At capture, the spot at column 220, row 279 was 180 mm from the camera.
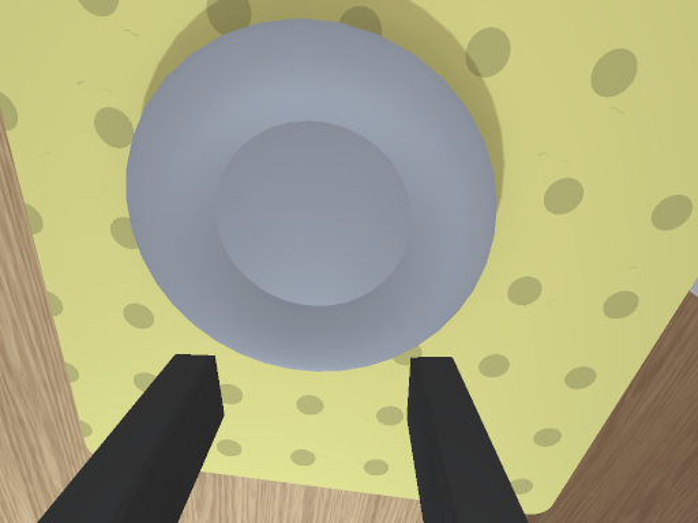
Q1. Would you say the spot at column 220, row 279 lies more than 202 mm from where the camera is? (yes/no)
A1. no

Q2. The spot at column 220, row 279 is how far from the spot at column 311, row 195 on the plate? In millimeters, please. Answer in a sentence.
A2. The spot at column 311, row 195 on the plate and the spot at column 220, row 279 are 60 mm apart.

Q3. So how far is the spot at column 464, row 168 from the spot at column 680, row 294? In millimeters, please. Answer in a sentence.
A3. The Euclidean distance from the spot at column 464, row 168 to the spot at column 680, row 294 measures 128 mm.

